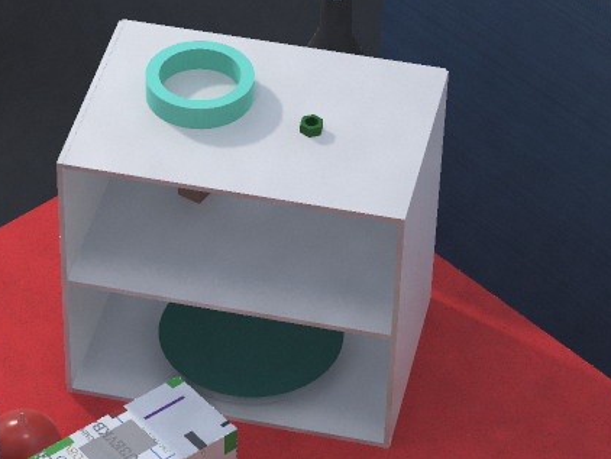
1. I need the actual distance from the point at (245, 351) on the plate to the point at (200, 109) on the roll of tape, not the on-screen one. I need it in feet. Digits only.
1
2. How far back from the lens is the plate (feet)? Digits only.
9
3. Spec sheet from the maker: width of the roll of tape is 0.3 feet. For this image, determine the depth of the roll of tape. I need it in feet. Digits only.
7.6
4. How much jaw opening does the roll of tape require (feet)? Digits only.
0.3
